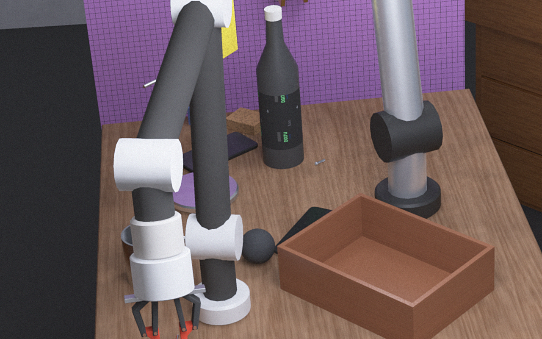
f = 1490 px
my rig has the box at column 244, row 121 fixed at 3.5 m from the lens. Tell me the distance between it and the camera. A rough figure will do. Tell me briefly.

3.5 m, as you mentioned.

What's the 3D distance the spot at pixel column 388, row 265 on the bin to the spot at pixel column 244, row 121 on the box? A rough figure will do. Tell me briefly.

0.7 m

